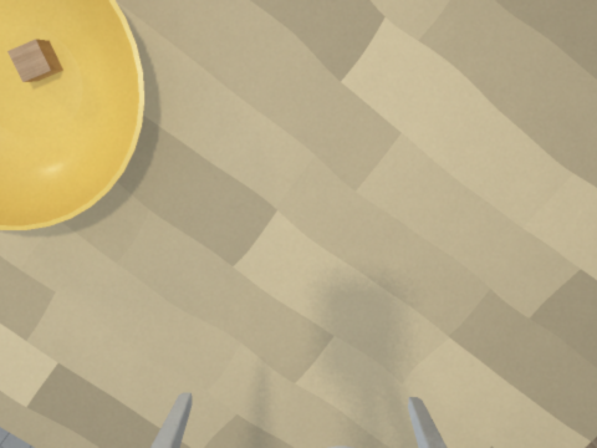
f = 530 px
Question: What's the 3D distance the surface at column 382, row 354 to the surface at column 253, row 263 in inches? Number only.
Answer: 4.9

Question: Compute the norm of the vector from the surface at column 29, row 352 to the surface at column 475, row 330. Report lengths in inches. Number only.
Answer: 13.7

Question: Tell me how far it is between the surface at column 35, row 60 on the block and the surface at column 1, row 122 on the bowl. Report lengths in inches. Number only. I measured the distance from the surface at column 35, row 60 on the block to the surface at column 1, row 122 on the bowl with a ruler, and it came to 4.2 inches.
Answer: 4.2

